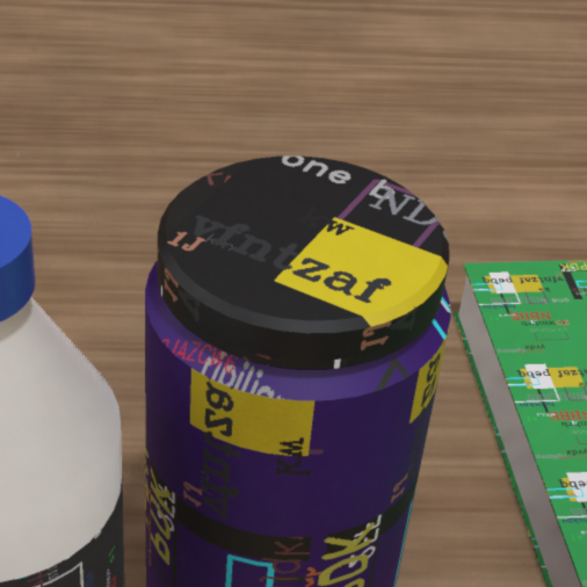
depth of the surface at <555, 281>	50.9 cm.
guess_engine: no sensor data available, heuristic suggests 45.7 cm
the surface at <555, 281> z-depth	50.9 cm.
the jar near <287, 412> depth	30.8 cm.
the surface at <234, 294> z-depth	30.2 cm.
